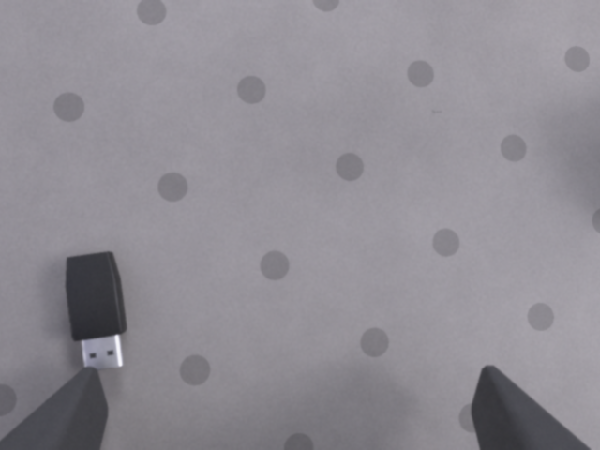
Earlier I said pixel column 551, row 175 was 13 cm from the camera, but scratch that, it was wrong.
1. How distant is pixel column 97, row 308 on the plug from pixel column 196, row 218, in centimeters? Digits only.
2.9
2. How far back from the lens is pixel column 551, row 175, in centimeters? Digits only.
14.6
